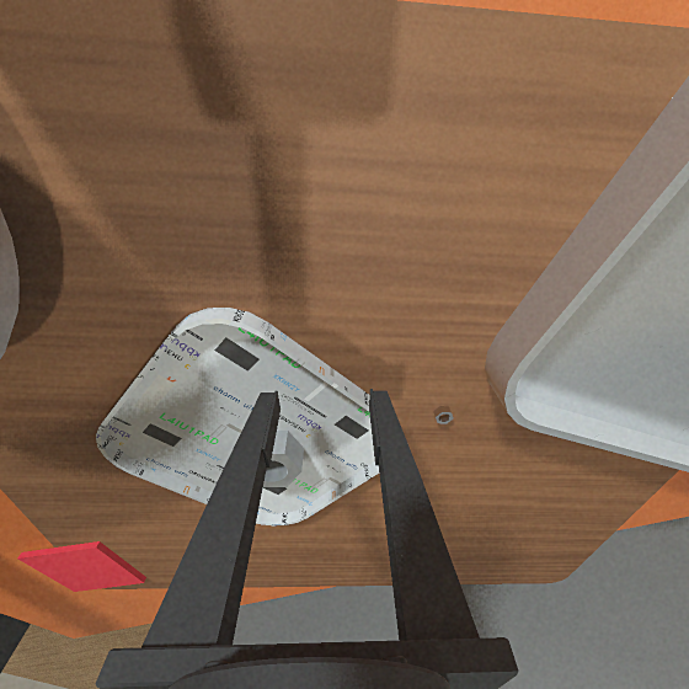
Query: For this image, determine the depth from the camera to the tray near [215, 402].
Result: 0.18 meters or so.
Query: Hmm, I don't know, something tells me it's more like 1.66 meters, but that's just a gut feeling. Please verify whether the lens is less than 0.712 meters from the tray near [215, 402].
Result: yep
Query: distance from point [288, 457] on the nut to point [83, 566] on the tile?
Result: It comes to 0.254 meters.
